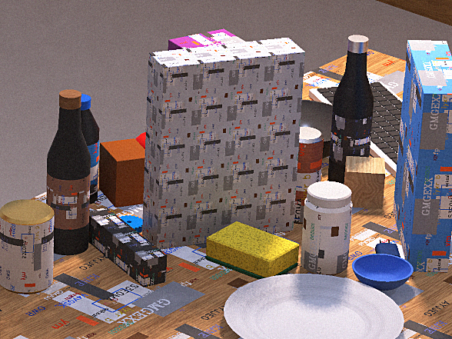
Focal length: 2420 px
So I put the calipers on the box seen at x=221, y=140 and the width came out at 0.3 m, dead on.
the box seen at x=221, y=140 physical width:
0.3 m
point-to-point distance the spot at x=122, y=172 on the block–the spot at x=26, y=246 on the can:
0.43 m
